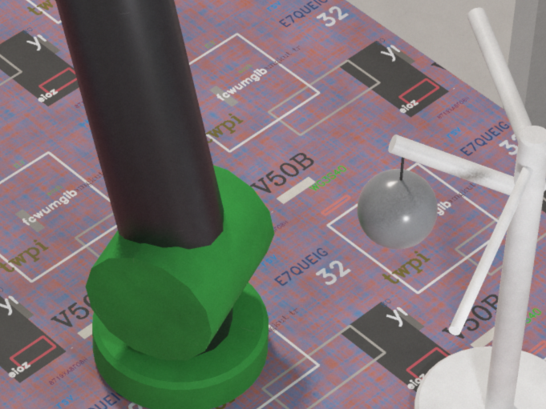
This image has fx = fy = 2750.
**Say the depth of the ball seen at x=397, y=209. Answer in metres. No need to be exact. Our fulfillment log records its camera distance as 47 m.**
47 m can't be right. It looks like about 1.9 m.

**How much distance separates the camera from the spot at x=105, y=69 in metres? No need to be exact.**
It's about 1.9 m away.

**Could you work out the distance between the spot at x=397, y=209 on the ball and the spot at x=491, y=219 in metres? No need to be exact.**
About 0.3 m apart.

